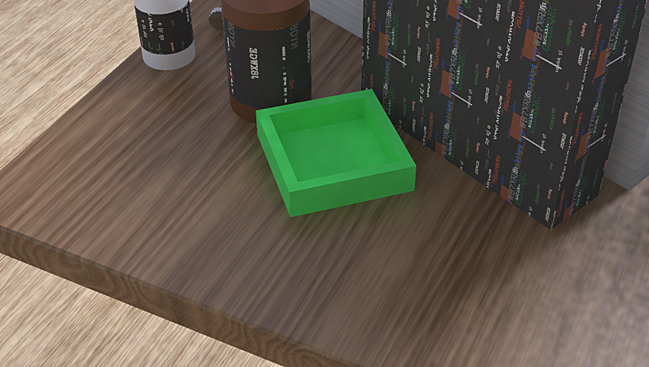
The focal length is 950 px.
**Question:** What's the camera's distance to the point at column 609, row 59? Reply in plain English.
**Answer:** Close to 54.8 cm.

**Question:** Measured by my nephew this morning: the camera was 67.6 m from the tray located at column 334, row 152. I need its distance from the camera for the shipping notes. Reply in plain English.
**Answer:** It looks closer to 67.6 cm, so I'd double-check that 67.6 m.

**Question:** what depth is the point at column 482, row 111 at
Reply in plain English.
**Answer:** Its depth is about 61.9 cm.

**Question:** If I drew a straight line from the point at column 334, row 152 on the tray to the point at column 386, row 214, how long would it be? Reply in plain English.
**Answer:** 7 cm or so.

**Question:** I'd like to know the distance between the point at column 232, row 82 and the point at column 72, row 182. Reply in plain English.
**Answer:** That's roughly 13.6 cm.

